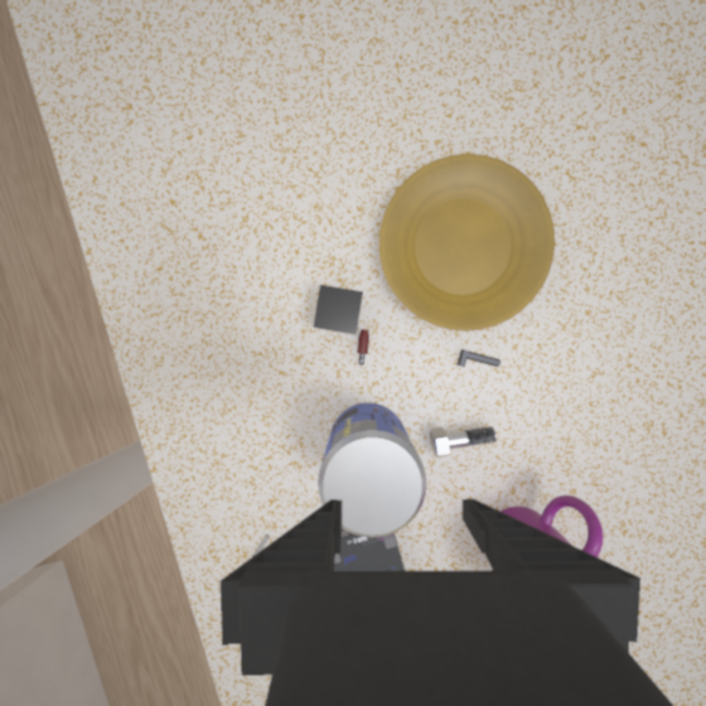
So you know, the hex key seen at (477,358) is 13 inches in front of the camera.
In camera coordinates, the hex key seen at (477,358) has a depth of 13 inches.
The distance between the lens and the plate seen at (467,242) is 13 inches.
